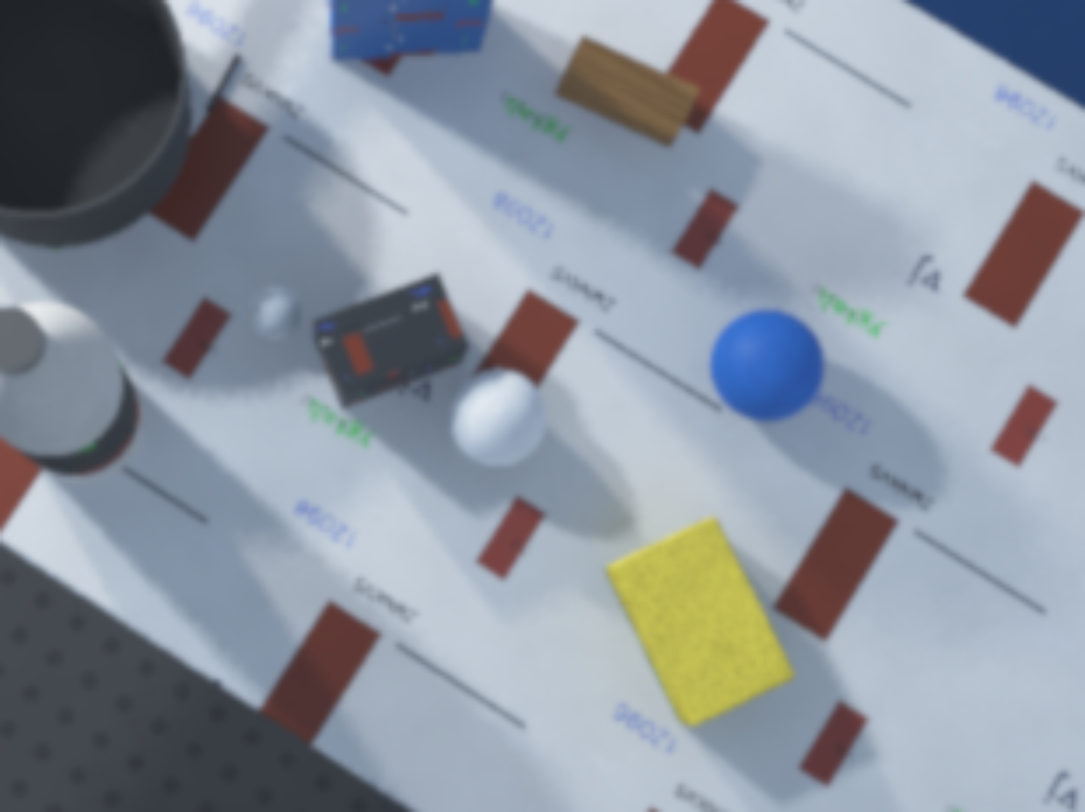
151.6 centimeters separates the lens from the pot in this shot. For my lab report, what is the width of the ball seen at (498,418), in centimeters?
6.3 centimeters wide.
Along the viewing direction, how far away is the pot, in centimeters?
It's 151.6 centimeters, as stated.
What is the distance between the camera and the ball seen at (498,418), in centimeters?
141.4 centimeters.
